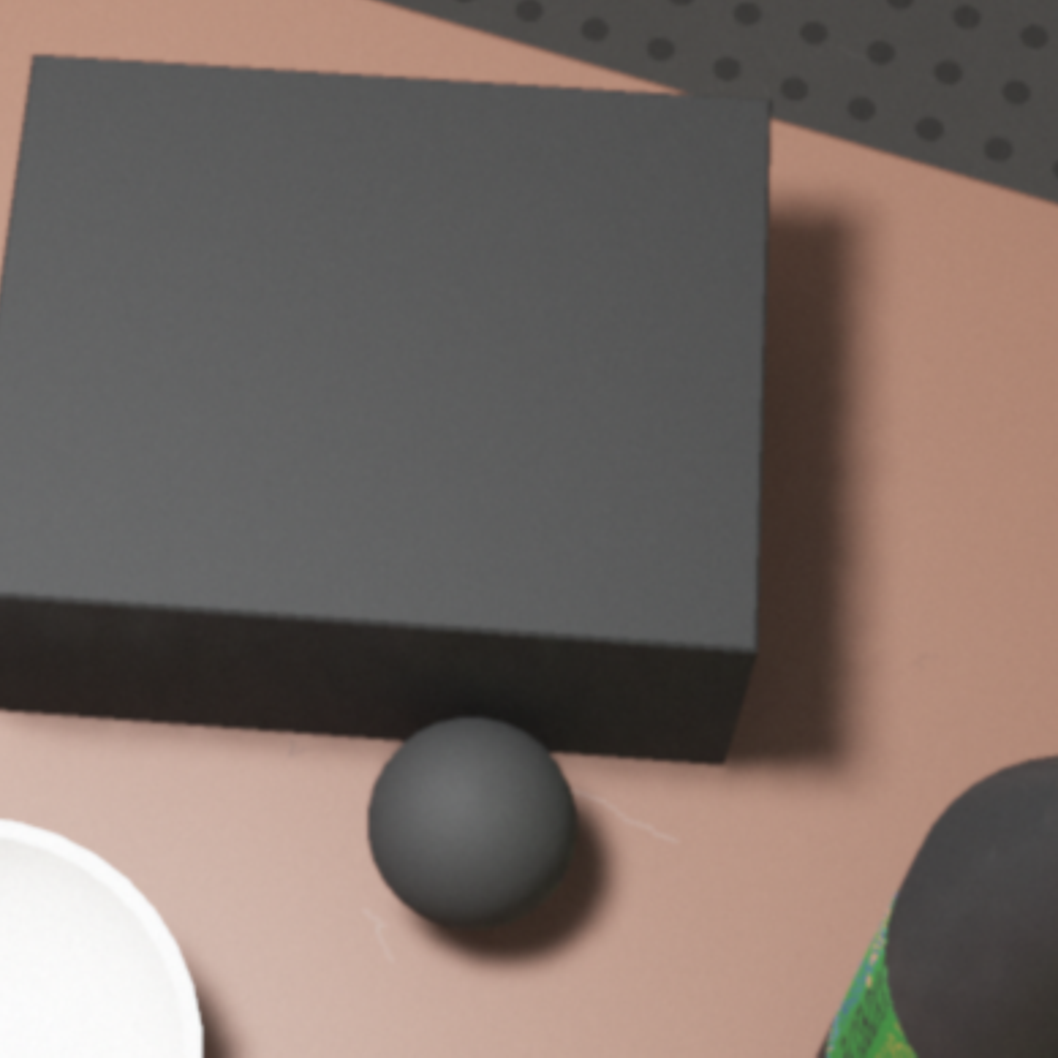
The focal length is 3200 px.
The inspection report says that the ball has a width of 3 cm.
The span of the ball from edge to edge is 3 cm.
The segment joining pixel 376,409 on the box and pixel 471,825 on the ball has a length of 6.2 cm.
